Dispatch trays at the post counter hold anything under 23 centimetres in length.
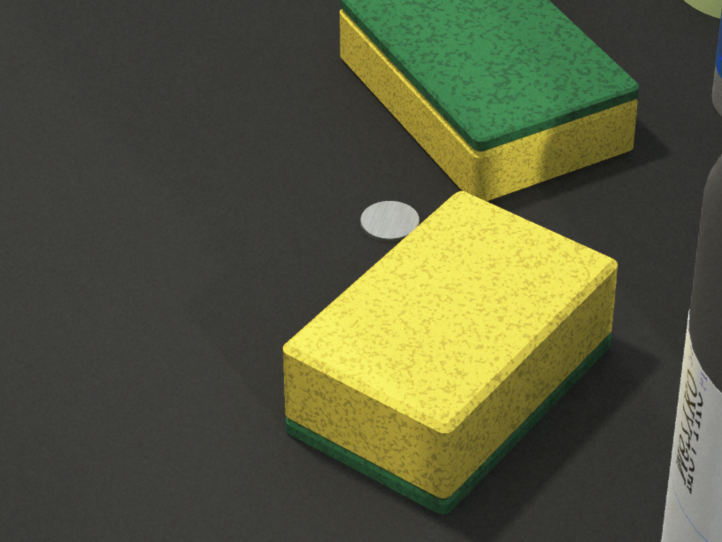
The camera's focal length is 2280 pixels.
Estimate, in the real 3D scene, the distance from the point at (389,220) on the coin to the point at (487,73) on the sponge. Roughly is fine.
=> about 6 centimetres
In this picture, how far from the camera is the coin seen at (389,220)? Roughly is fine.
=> about 78 centimetres
